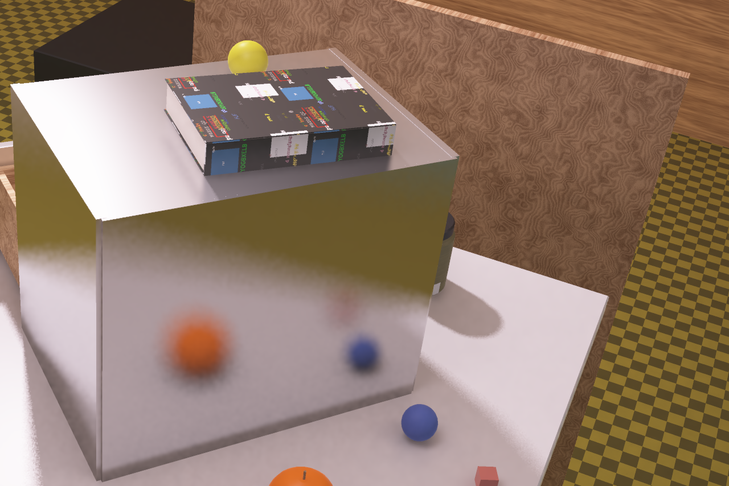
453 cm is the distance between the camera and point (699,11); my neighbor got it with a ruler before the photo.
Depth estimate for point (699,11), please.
453 cm

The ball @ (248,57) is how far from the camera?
around 140.8 cm

